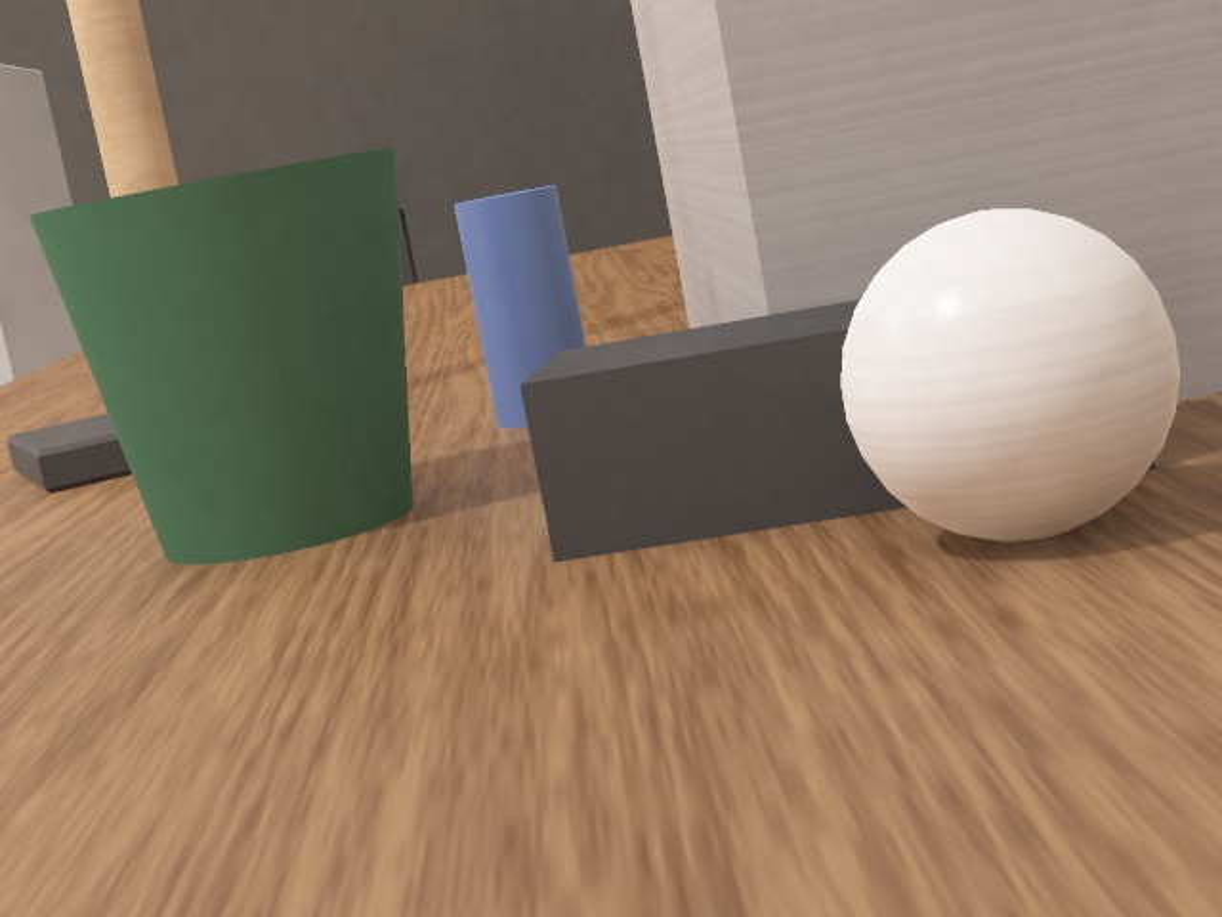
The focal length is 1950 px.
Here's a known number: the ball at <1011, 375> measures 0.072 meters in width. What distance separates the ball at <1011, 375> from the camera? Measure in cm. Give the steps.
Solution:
Actual size = 7.2 cm (given)
Opposite edges: (892, 493), (1130, 256)
Size in the image = sqrt((1130 - 892)^2 + (493 - 256)^2) = 336 px
Depth = focal length * actual size / size in the image = 1950 * 7.2 / 336 = 41.8 cm
